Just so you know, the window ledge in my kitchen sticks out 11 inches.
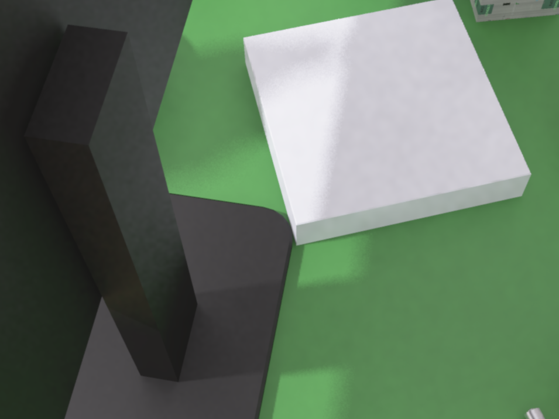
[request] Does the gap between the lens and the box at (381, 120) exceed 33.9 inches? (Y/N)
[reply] N
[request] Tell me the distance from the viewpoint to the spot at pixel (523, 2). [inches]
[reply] 27.3 inches
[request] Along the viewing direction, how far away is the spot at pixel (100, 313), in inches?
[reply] 22.7 inches
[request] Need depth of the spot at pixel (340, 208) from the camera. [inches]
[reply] 23.2 inches
